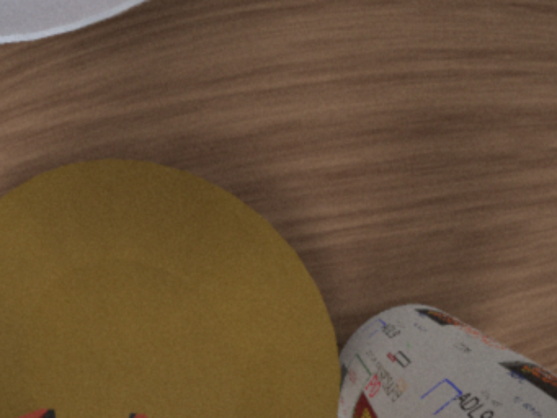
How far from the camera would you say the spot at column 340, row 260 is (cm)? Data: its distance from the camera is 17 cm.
17 centimeters.

